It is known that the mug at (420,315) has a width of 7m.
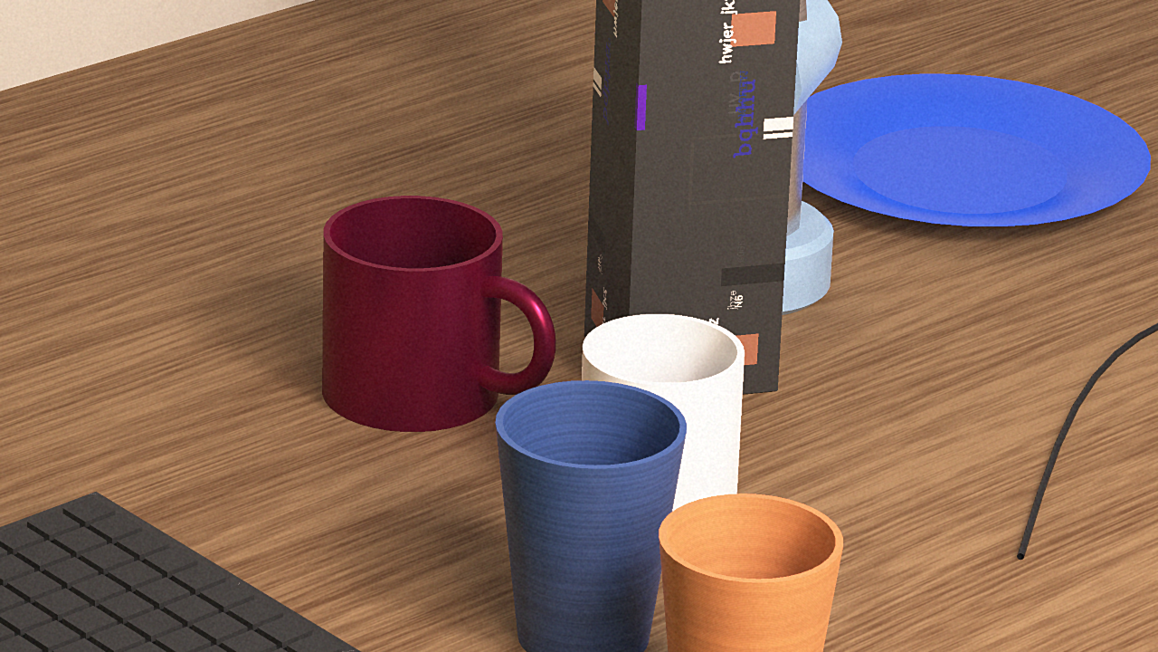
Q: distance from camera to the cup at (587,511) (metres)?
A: 1.82m
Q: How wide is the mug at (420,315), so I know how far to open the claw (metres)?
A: Roughly 0.11m. The 7m figure must have the wrong number or unit.
